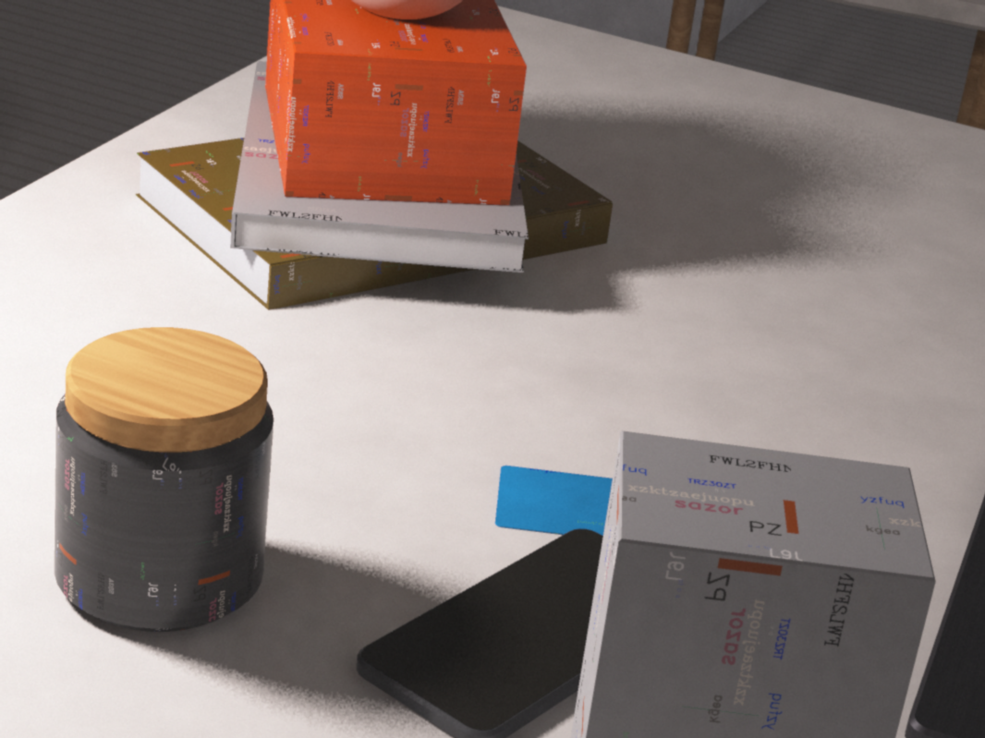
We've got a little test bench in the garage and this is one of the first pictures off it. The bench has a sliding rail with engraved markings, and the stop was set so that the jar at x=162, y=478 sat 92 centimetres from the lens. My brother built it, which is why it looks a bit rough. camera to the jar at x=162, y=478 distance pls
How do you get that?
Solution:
Distance ≈ 92.0 cm (as stated)
There's nothing to calculate: the depth is 92.0 cm.
